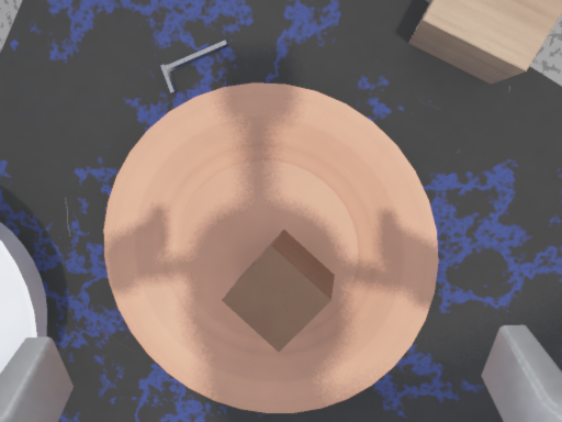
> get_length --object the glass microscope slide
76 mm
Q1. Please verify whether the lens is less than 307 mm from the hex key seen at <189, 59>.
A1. yep

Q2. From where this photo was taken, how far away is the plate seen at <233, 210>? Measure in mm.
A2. 239 mm

